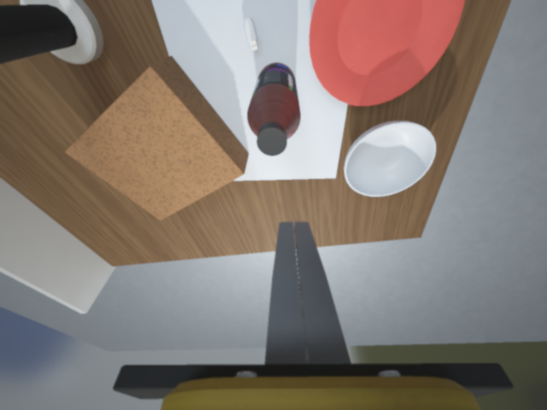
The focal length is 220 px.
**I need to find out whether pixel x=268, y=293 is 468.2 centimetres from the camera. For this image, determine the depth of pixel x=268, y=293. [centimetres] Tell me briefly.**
262.6 centimeters or so.

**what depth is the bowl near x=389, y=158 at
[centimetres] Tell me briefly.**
The depth is 44.3 centimeters.

